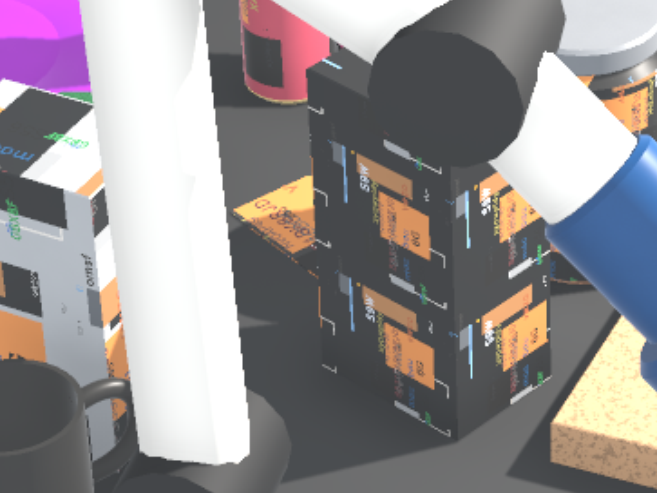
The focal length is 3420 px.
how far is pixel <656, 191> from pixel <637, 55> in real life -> 0.38 m.
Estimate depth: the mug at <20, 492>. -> 1.56 m.
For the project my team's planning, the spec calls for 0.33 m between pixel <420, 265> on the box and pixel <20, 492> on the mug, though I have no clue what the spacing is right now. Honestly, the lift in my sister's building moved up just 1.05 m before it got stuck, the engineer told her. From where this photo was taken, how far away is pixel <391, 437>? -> 1.67 m.
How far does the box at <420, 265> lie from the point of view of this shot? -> 1.62 m.
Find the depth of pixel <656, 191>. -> 1.31 m.
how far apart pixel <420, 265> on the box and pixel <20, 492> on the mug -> 0.22 m.
